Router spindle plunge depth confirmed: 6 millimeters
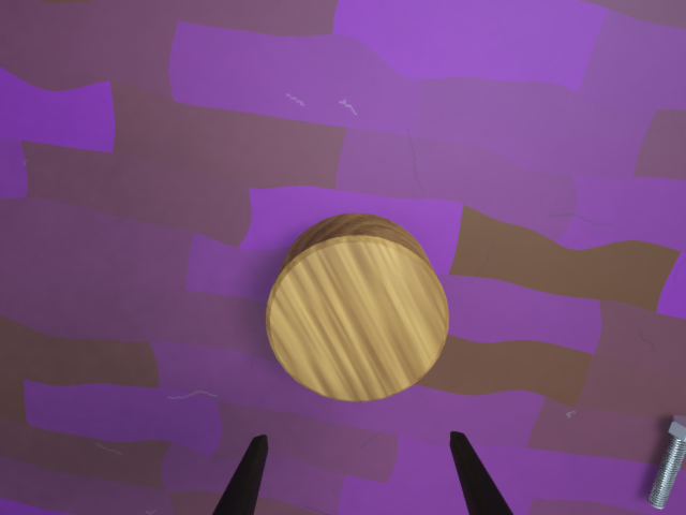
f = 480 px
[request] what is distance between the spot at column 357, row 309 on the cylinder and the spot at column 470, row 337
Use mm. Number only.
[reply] 57
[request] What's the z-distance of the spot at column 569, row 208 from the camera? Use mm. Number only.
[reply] 156
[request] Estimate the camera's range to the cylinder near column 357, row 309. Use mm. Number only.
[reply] 135
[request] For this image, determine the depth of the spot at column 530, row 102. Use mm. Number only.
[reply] 146
